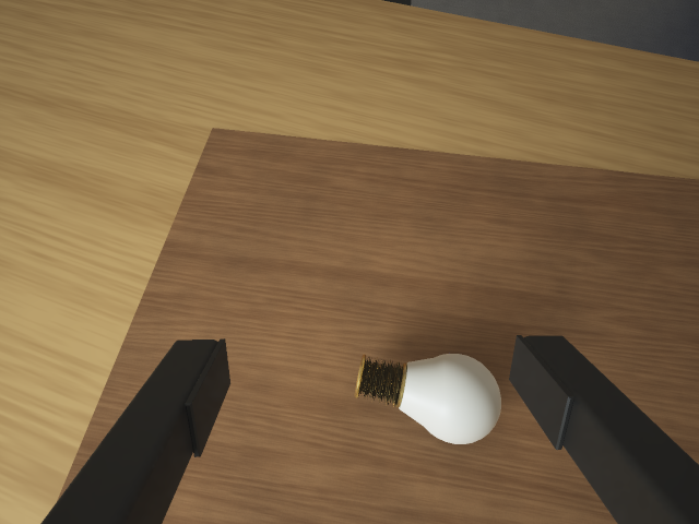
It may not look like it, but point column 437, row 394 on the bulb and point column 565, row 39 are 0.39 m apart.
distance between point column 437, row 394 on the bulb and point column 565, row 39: 0.39 m
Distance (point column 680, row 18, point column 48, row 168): 2.644 m
